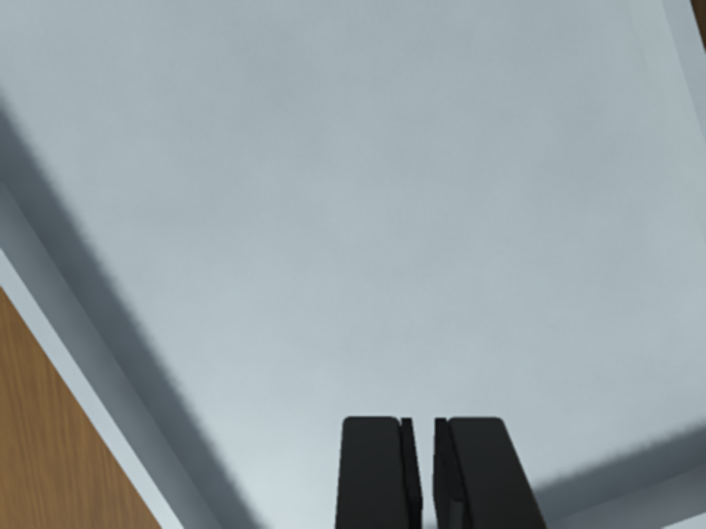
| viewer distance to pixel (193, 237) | 20.1 cm. |
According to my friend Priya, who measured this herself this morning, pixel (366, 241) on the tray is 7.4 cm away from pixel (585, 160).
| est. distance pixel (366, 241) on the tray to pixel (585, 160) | 7.4 cm. |
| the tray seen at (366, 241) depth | 20.2 cm. |
